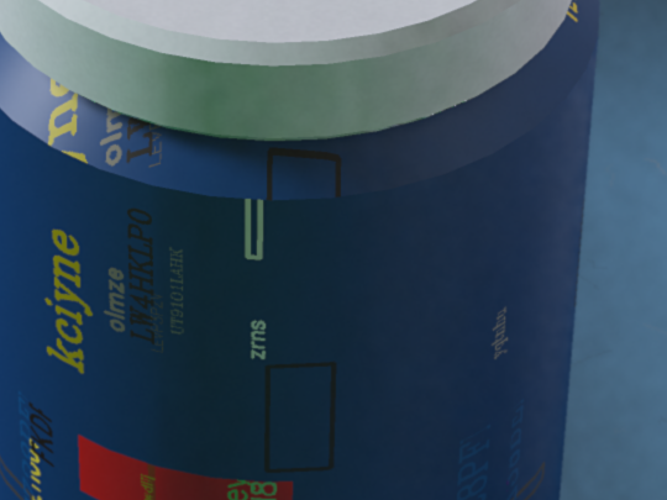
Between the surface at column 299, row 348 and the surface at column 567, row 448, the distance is 0.151 m.
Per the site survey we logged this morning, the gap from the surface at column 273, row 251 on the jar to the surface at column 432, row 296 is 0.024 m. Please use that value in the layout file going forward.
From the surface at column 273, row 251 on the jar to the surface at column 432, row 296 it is 0.024 m.
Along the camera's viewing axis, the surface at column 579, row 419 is 0.585 m out.
